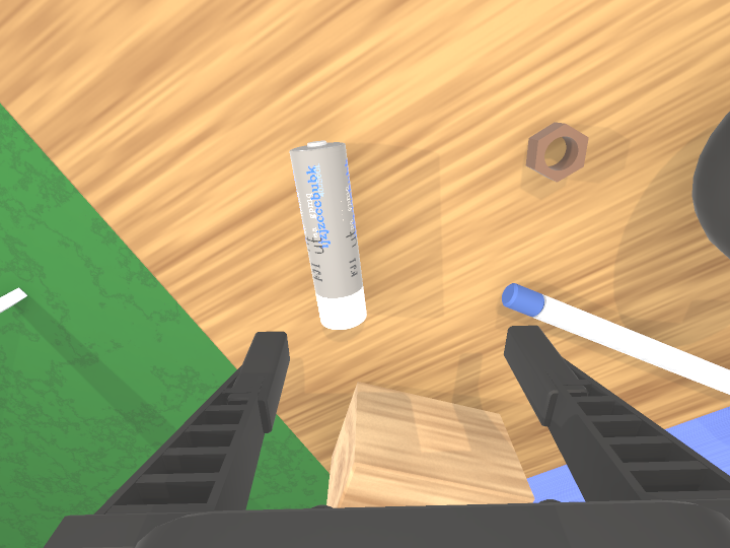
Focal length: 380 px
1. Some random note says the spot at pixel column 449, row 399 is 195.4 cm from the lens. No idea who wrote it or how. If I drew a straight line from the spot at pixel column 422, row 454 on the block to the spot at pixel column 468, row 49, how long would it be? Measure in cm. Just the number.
14.3
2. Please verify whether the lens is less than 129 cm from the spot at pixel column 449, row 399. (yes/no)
yes
